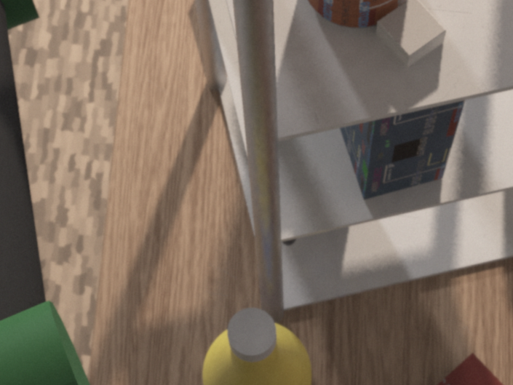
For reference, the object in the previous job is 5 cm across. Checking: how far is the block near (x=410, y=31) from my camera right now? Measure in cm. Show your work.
Actual span ≈ 3.1 cm
Edge pixels: (391, 49), (430, 14)
Apparent span = √((430 − 391)² + (49 − 14)²) = 52 px
Focal length ≈ 1260 px
Depth = focal length × actual span / apparent span = 1260 × 3.1 / 52 = 75.1 cm
